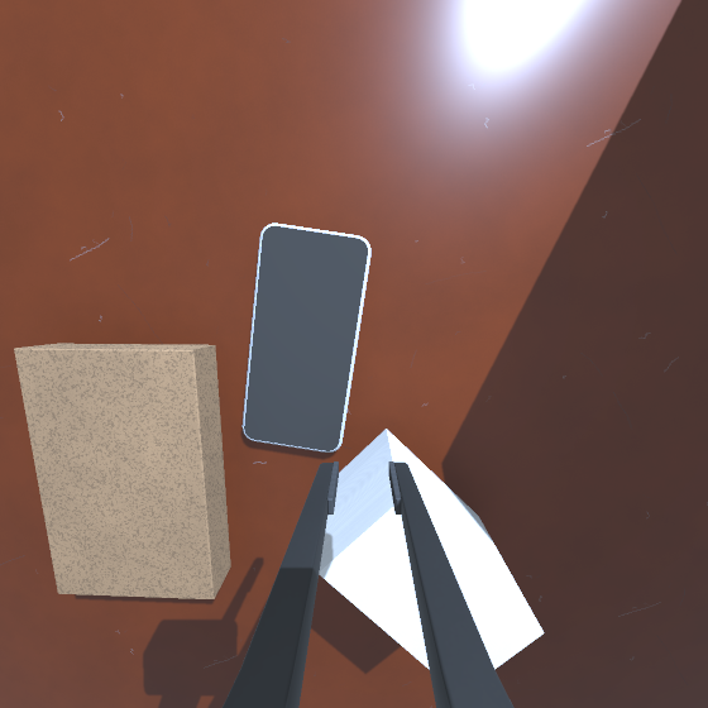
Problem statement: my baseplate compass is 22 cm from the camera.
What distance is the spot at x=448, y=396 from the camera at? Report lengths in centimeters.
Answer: Roughly 19.2 cm.
